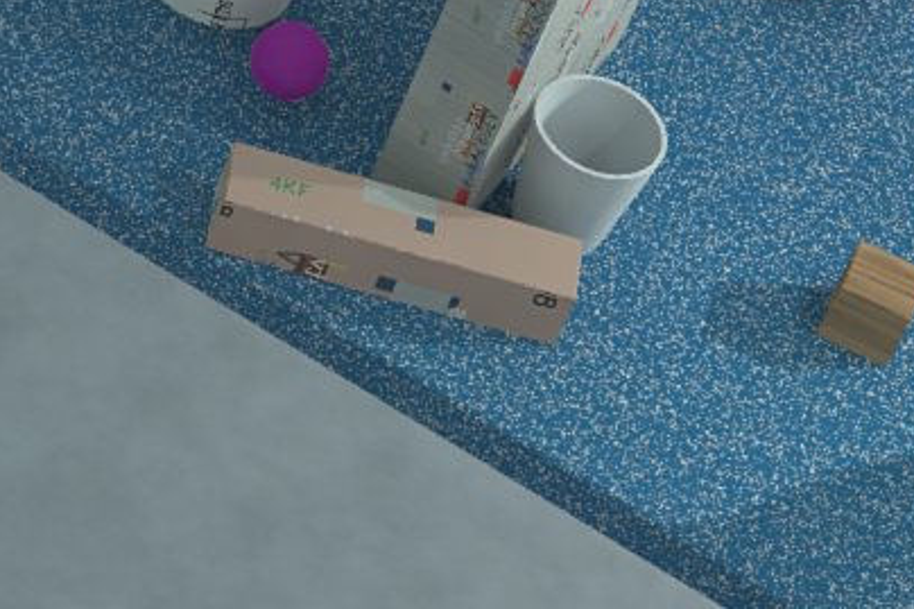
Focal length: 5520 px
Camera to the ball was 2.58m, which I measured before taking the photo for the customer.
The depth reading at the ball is 2.58m.
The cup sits 2.61m from the camera.
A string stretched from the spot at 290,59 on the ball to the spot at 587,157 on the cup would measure 0.15m.
